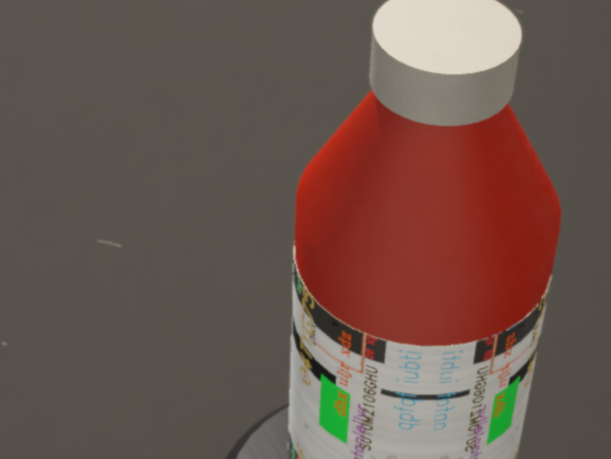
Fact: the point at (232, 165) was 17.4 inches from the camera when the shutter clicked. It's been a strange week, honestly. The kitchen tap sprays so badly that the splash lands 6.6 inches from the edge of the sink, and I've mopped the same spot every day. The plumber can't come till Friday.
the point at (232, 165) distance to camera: 17.4 inches
